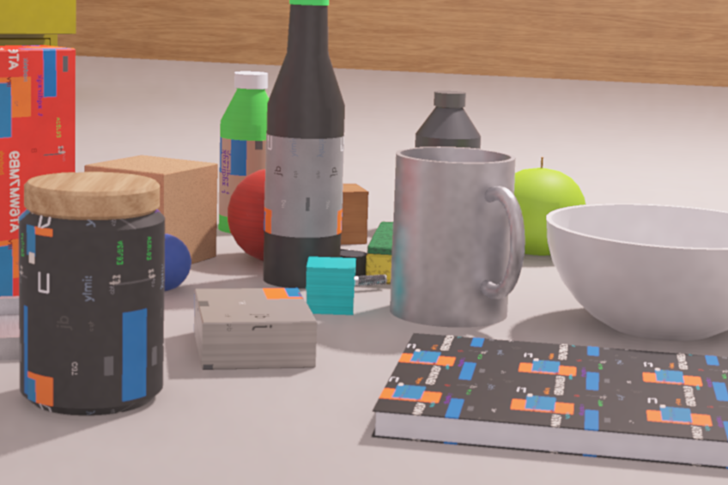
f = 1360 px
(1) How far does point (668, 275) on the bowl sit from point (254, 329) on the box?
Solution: about 26.8 cm
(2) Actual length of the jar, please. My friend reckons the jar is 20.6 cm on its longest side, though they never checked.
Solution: about 13.3 cm
